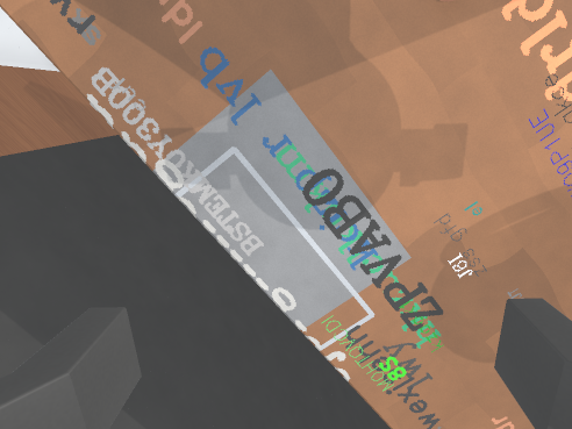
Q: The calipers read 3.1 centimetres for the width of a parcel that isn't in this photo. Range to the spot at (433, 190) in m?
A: The distance between the lens and the spot at (433, 190) is 0.201 m.
